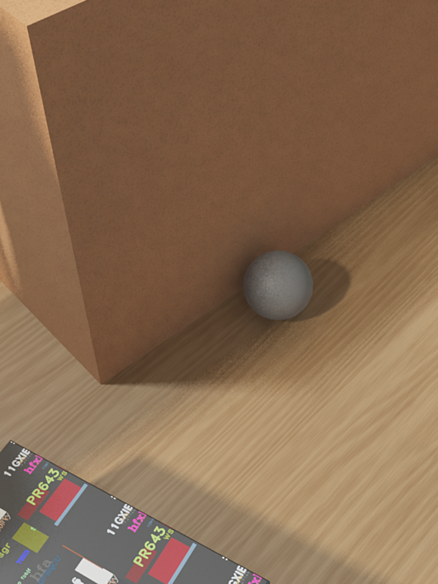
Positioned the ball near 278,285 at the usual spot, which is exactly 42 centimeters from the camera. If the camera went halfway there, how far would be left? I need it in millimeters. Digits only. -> 210
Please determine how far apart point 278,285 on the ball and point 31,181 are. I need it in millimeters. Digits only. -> 137
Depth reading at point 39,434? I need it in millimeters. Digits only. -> 402
